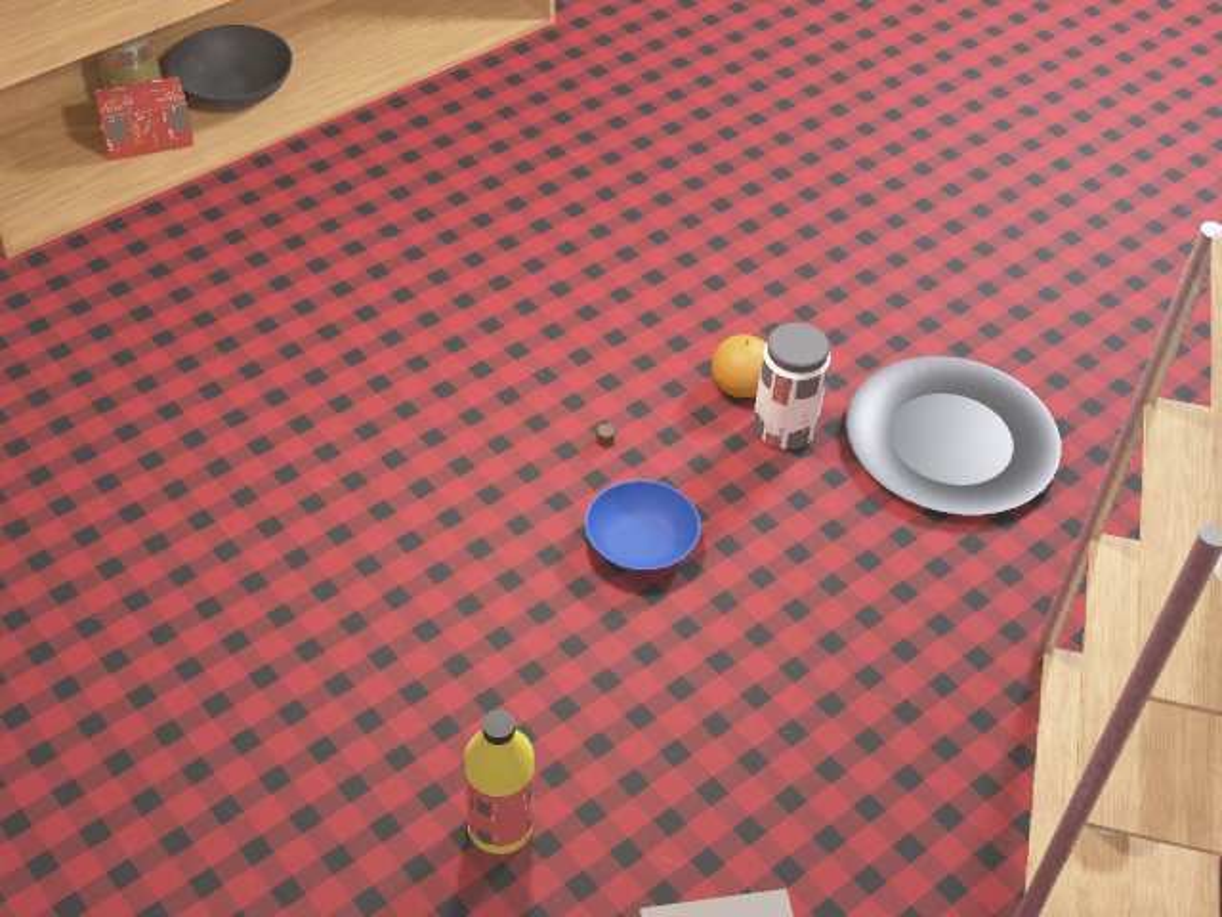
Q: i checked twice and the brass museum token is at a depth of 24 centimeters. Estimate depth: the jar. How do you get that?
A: Physical span ≈ 7.5 cm
Endpoints: (760, 380), (824, 392)
Apparent span = √((824 - 760)² + (392 - 380)²) = 65 px
Focal length ≈ 1690 px
Distance from the camera = focal length · physical span / apparent span = 1690 · 7.5 / 65 = 195.0 cm
